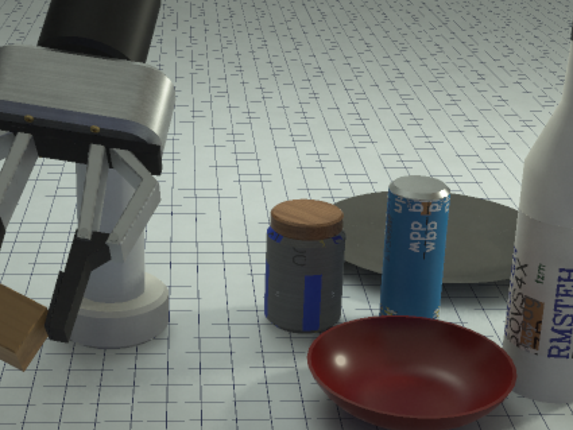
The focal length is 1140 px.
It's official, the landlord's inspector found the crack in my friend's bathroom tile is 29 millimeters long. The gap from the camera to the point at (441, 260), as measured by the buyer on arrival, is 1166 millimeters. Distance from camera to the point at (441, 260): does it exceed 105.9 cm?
Yes.
